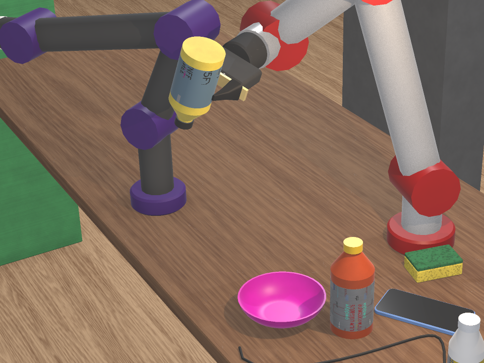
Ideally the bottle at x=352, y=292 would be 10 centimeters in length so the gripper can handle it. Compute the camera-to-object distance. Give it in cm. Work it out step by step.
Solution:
Actual size ~ 16.8 cm
Endpoints: (351, 339), (353, 237)
Apparent size = sqrt((353 - 351)**2 + (339 - 237)**2) = 102 px
Focal length ~ 1070 px
Distance = focal length * actual size / apparent size = 1070 * 16.8 / 102 = 176.2 cm
